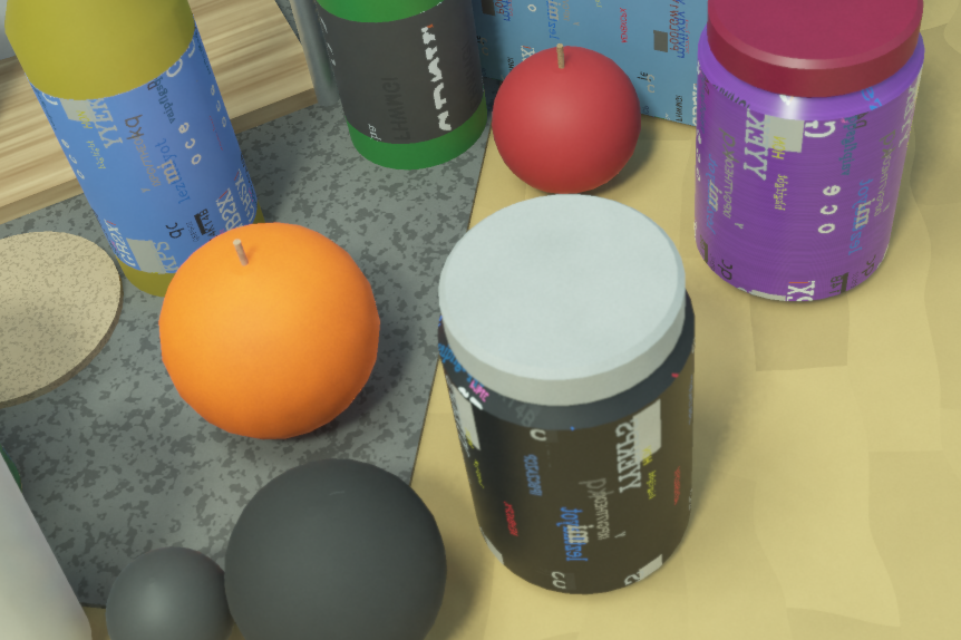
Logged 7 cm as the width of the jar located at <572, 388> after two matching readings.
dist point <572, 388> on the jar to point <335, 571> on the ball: 9 cm.
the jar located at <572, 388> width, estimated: 7 cm.
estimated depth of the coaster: 53 cm.
